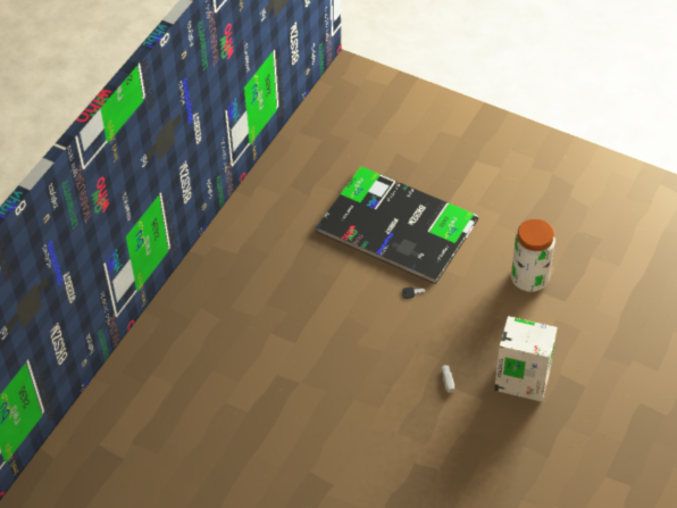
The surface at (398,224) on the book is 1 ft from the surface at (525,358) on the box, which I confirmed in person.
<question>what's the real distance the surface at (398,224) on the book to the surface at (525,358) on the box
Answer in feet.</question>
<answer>It's 1 ft.</answer>
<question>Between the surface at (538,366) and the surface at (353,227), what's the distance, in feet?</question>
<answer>Straight line: 1.1 ft.</answer>
